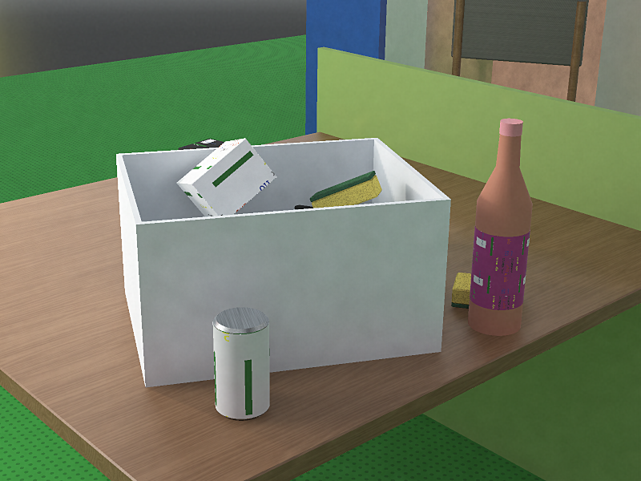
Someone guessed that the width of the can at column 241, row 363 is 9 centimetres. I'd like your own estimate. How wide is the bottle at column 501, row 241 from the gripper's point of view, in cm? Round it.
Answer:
approx. 7 centimetres
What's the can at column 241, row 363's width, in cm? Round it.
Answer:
approx. 6 centimetres
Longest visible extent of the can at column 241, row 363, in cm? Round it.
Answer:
approx. 13 centimetres
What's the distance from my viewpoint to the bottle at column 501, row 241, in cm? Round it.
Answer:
approx. 134 centimetres
